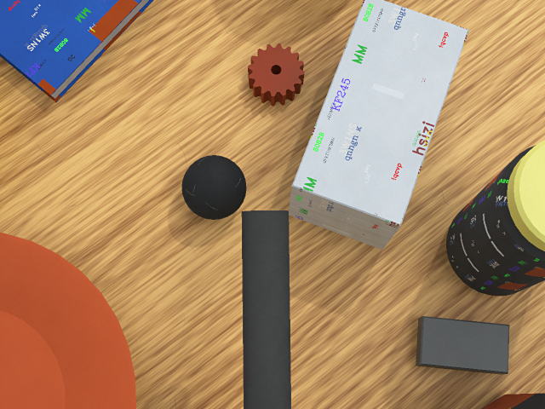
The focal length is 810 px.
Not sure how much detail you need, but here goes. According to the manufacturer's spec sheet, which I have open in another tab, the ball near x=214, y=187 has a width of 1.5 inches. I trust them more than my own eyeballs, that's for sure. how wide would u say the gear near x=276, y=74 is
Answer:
1.4 inches wide.
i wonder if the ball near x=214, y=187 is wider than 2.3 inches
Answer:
No.
